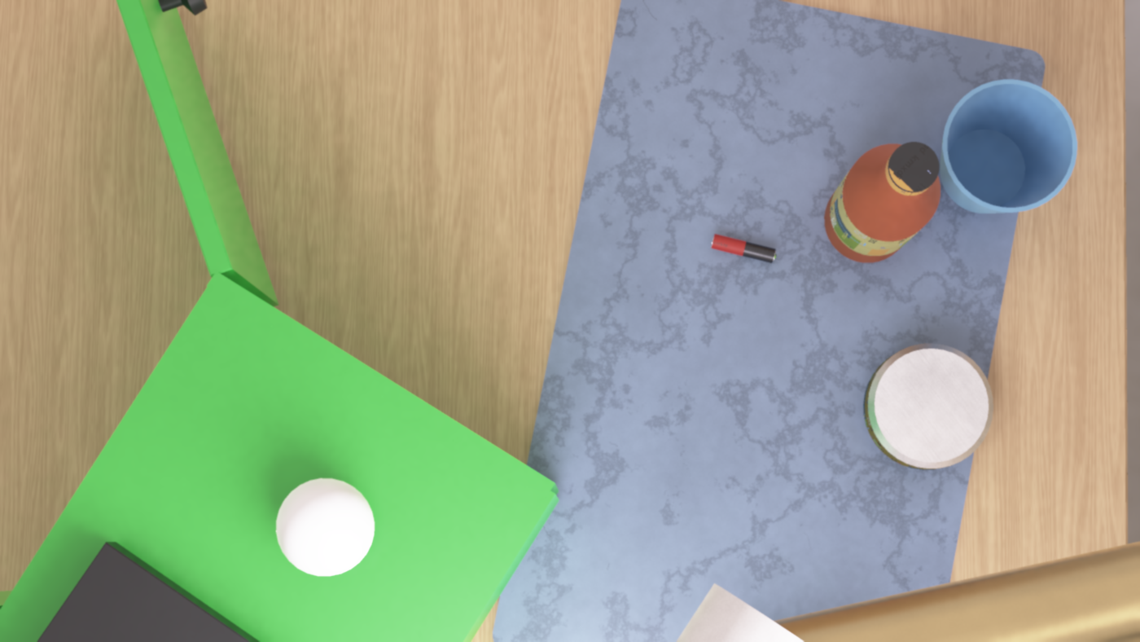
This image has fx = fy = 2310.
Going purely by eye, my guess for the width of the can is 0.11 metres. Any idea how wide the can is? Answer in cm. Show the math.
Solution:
Depth ≈ 156.1 cm
Opposite edges: (864, 420), (991, 392)
Apparent span = √((991 − 864)² + (420 − 392)²) = 130 px
Real span = depth × apparent span / focal length = 156.1 × 130 / 2310 = 8.8 cm
